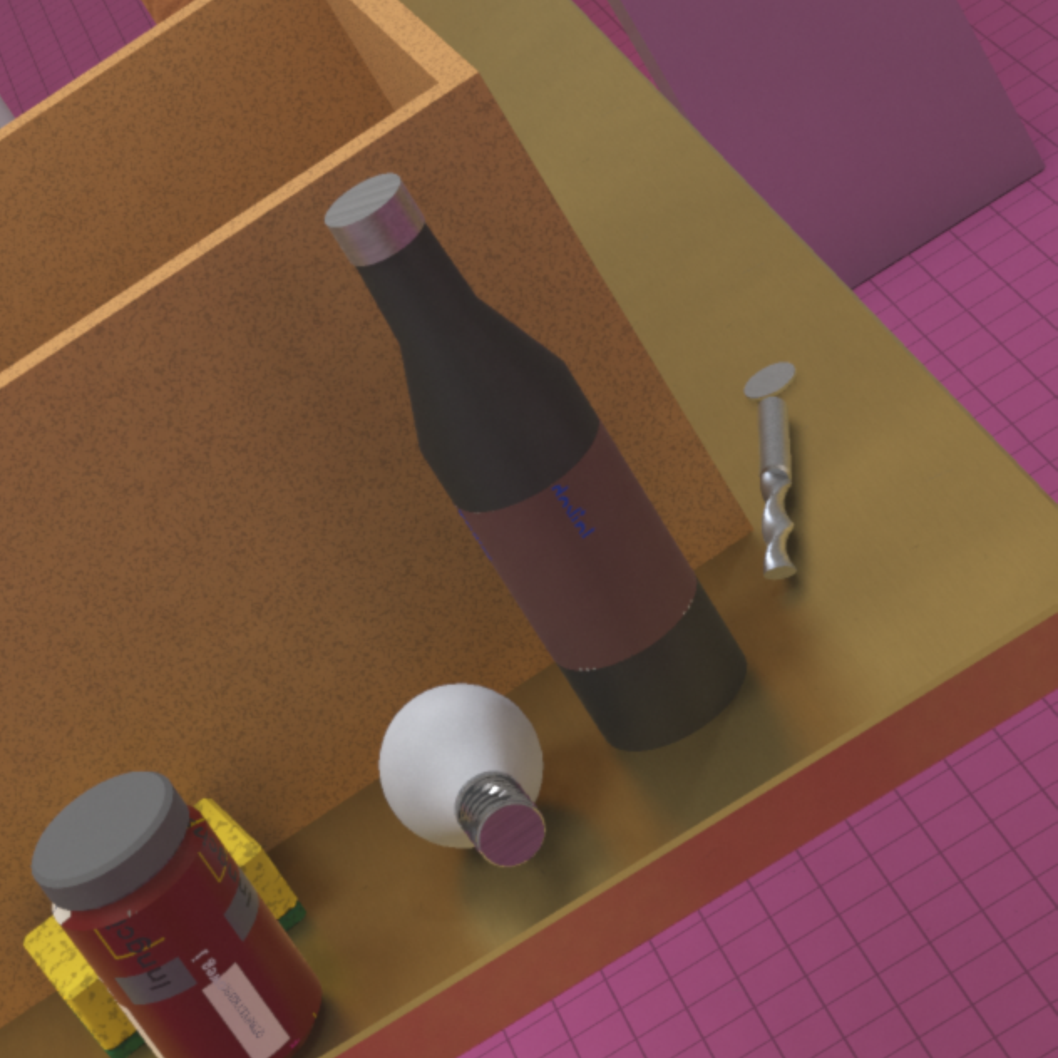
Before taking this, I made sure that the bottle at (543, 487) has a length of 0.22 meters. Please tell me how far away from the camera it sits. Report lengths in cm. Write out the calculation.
Actual span: about 22.0 cm (your figure)
Opposite edges: (355, 188), (694, 730)
Apparent span = sqrt((694 - 355)^2 + (730 - 188)^2) = 639 px
Focal length: about 3690 px
Distance from the camera = focal length * actual span / apparent span = 3690 * 22.0 / 639 = 127.0 cm
